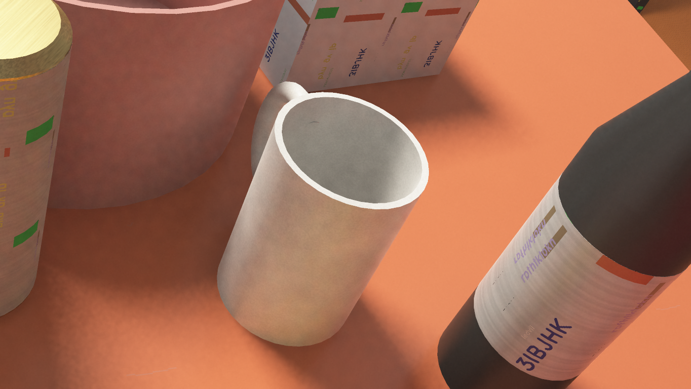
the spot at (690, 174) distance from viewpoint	0.284 metres
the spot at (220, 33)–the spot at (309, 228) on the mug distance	0.091 metres
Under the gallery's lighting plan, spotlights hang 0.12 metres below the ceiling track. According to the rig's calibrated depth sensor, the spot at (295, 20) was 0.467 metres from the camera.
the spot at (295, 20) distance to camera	0.467 metres
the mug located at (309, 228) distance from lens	0.321 metres
